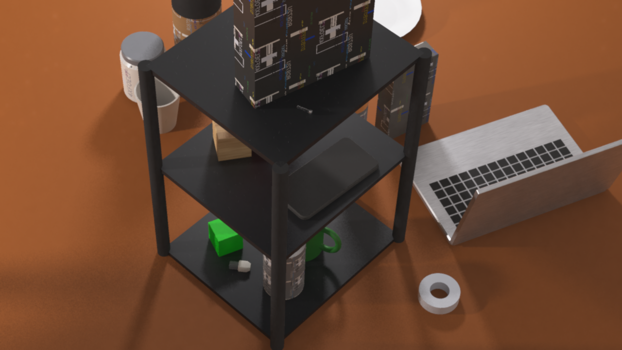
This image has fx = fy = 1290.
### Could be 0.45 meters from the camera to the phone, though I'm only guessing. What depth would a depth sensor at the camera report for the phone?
Somewhere near 1.93 meters.

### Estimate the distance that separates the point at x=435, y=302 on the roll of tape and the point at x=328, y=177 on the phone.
Estimated: 0.29 meters.

